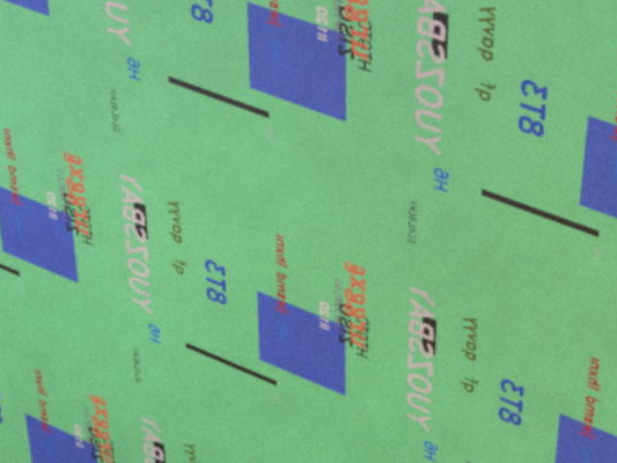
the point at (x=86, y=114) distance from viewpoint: 43 cm.
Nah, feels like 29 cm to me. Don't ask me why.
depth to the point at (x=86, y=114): 43 cm.
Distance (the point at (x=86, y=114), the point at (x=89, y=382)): 9 cm.
